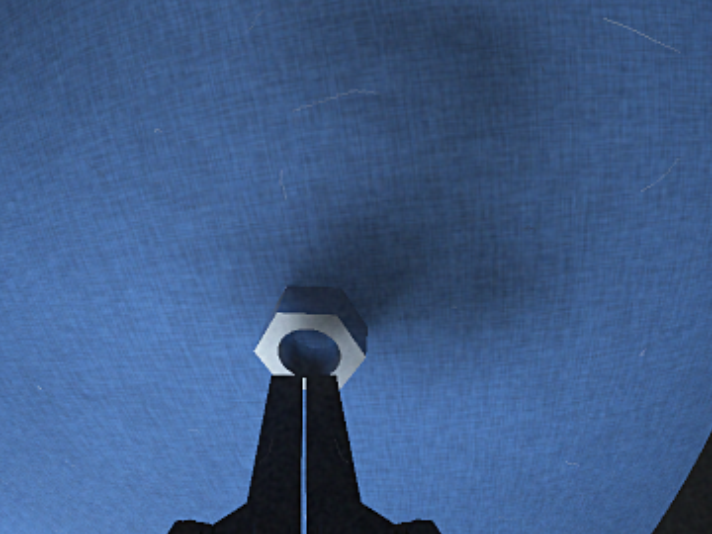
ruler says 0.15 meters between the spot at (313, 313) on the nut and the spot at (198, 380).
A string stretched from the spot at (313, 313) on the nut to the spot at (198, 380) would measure 0.15 meters.
